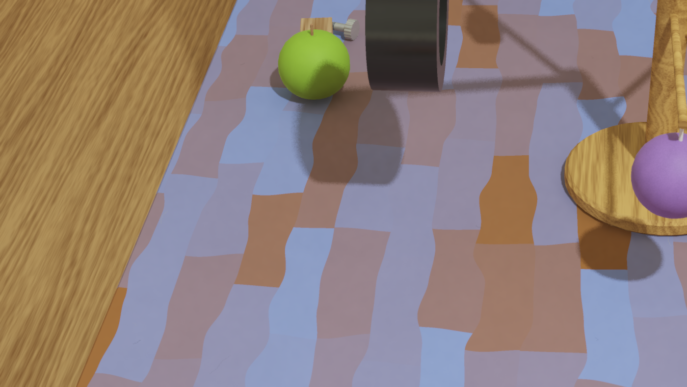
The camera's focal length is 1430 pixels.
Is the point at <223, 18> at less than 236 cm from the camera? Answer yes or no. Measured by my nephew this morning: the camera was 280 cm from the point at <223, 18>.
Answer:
No
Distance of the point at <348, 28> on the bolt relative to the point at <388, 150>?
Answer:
18.5 cm
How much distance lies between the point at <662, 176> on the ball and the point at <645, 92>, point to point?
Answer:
32.9 cm
